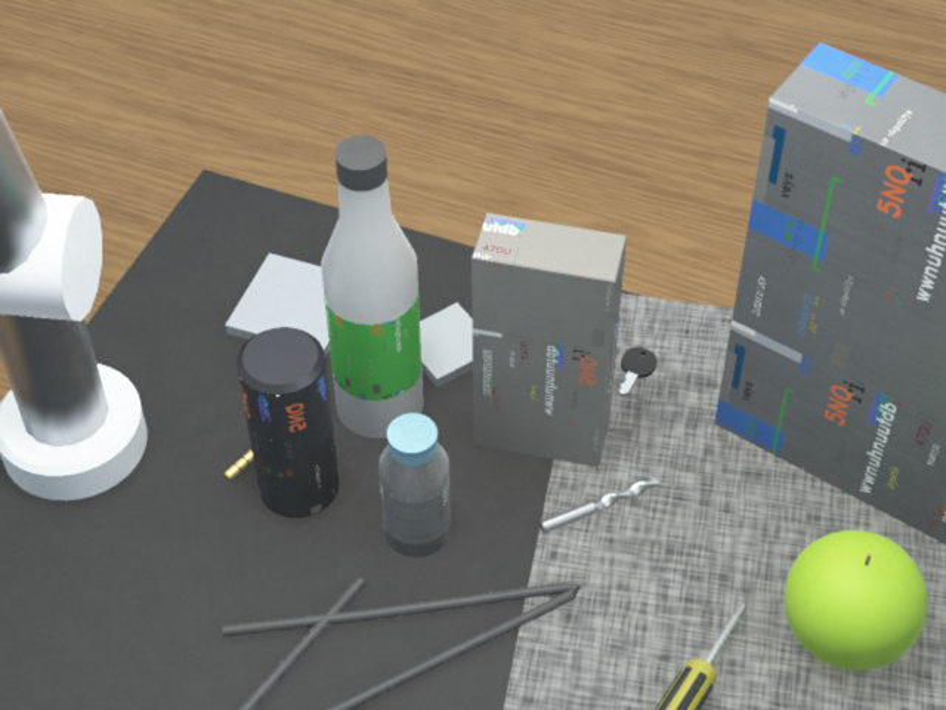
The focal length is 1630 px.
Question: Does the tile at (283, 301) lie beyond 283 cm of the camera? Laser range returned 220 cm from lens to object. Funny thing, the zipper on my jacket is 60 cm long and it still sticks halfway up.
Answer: nope

